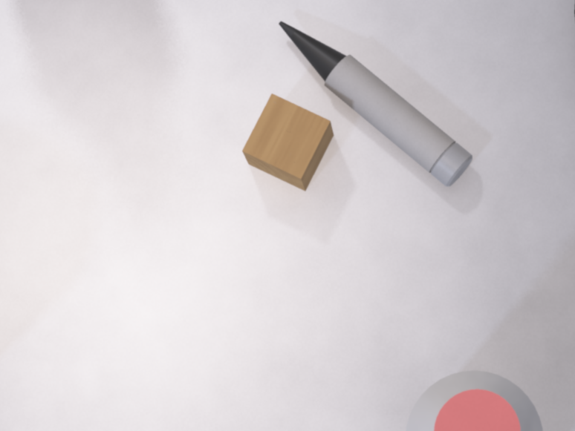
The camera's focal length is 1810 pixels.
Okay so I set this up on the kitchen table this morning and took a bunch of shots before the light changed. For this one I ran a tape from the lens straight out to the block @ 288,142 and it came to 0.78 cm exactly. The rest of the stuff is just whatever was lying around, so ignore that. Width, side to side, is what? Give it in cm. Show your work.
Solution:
0.78 cm can't be right, so I'll go by the picture.
Depth ≈ 77.6 cm
Edge pixels: (254, 125), (321, 158)
Size in pixels = √((321 − 254)² + (158 − 125)²) = 75 px
Actual size = depth × size in pixels / focal length = 77.6 × 75 / 1810 = 3.2 cm
